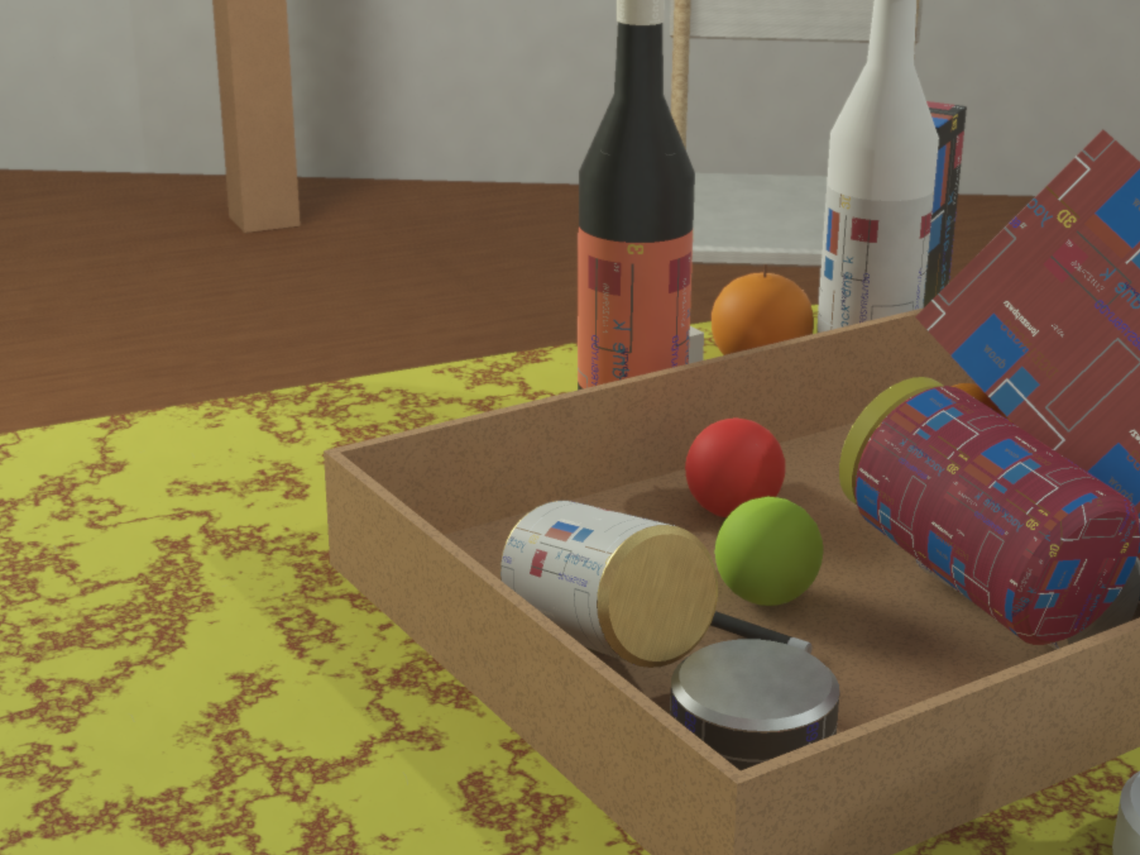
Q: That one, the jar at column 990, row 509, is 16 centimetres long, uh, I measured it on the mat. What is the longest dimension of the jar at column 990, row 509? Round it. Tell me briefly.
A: 16 centimetres.
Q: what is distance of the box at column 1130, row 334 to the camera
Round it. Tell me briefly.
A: 97 centimetres.
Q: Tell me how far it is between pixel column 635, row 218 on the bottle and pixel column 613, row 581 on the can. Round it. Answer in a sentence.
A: I get 33 centimetres.
